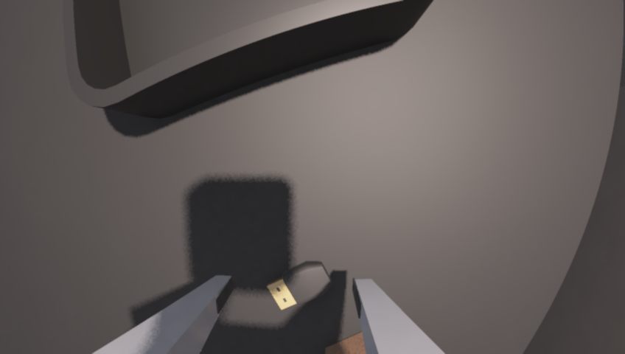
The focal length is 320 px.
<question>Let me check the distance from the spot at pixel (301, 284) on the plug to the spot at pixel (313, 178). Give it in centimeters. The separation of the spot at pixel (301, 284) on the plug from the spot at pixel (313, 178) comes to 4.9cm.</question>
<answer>A straight line from the spot at pixel (301, 284) on the plug to the spot at pixel (313, 178) would be 4.9 cm long.</answer>
